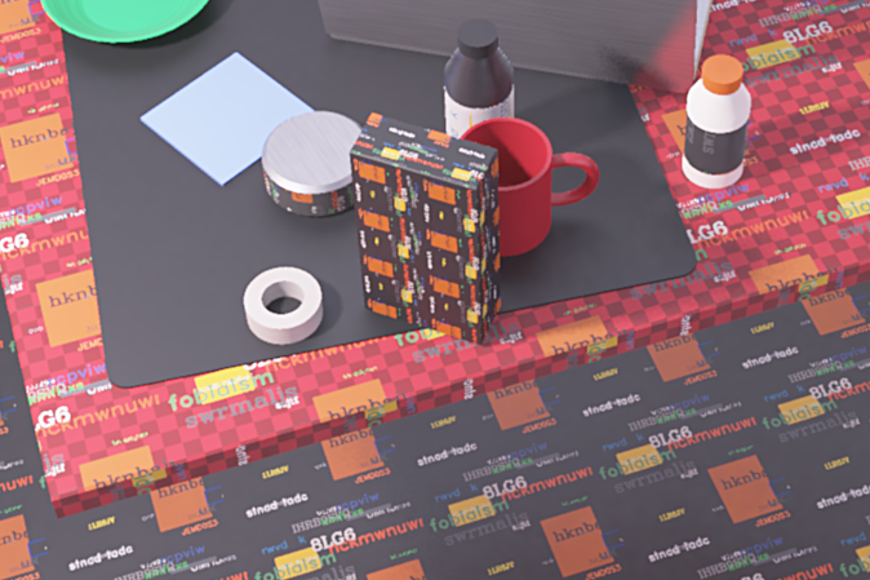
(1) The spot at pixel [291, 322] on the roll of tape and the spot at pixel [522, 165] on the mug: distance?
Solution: 0.22 m
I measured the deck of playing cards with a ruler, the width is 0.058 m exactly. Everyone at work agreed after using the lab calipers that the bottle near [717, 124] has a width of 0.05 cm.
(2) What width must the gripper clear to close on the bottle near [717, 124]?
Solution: About 0.05 m, going by the photo. Is 0.05 cm a typo?
